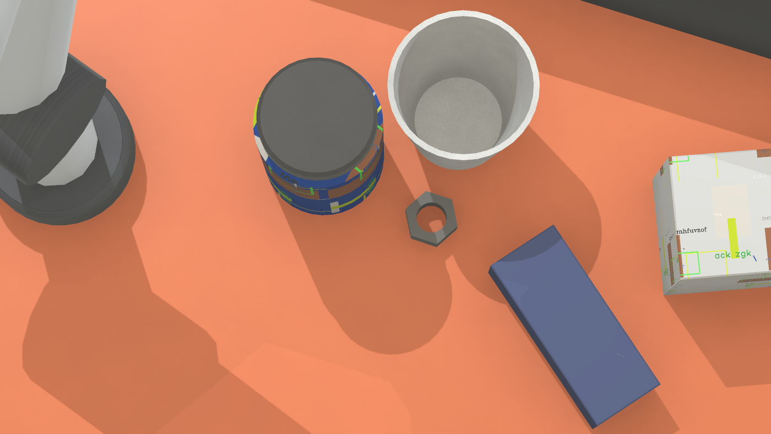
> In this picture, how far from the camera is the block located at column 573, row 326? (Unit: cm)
roughly 126.7cm
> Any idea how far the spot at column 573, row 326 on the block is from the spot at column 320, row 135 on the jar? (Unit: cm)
roughly 18.2cm
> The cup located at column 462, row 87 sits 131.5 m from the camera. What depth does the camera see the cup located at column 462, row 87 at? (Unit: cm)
About 131.5cm, going by the photo. Is 131.5 m a typo?
